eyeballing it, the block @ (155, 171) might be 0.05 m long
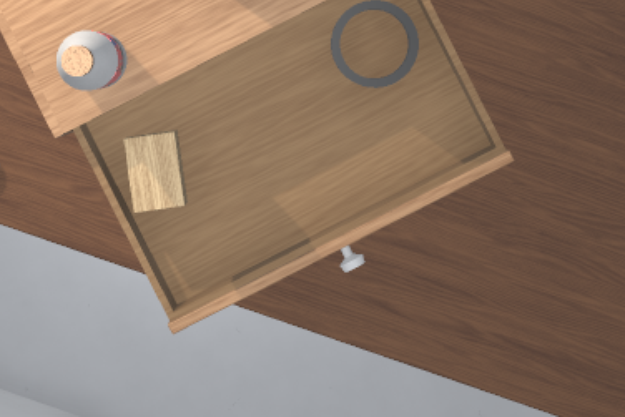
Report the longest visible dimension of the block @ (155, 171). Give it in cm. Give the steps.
Distance from the camera ≈ 243.4 cm
Edge pixels: (150, 133), (160, 207)
Span in the image = √((160 − 150)² + (207 − 133)²) = 75 px
Focal length ≈ 2260 px
Actual span = distance from the camera × span in the image / focal length = 243.4 × 75 / 2260 = 8.1 cm
